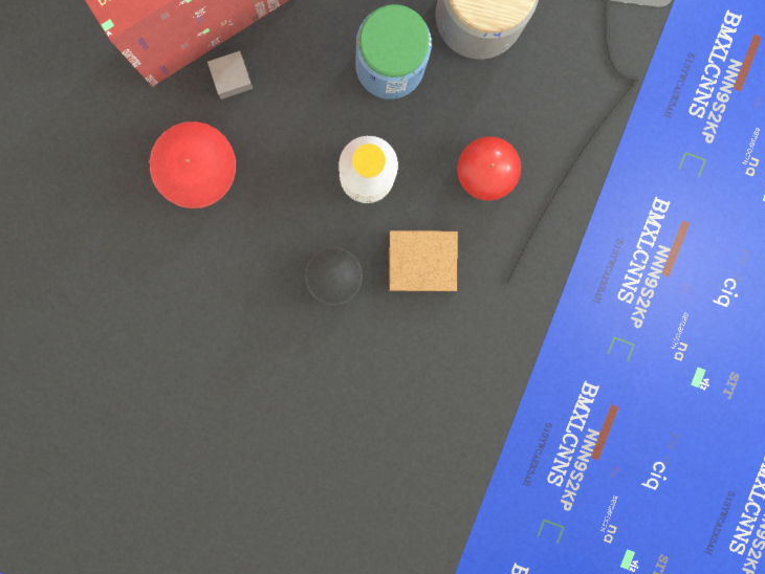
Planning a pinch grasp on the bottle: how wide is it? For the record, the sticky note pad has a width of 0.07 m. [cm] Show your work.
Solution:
Distance ≈ 134.1 cm
Edge pixels: (340, 169), (396, 169)
Apparent size = 396 - 340 = 56 px
Focal length ≈ 1460 px
Real size = distance · apparent size / focal length = 134.1 · 56 / 1460 = 5.1 cm
